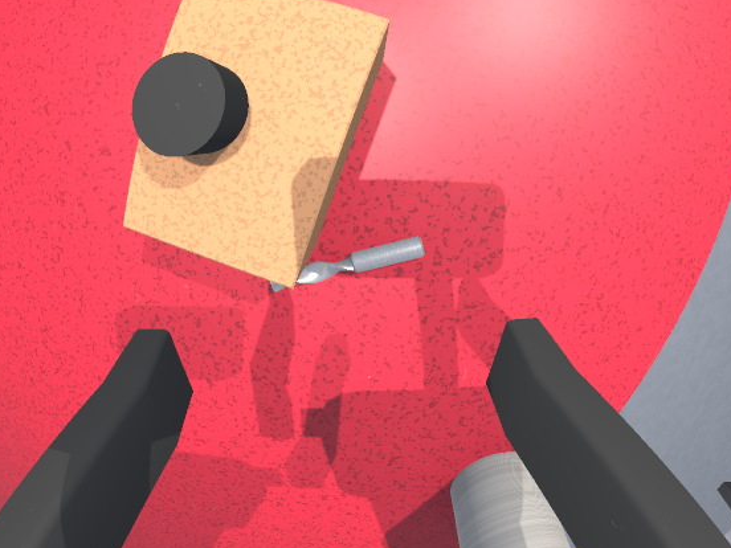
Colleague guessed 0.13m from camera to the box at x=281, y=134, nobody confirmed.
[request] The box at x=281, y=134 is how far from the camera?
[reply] Its depth is about 0.114m.
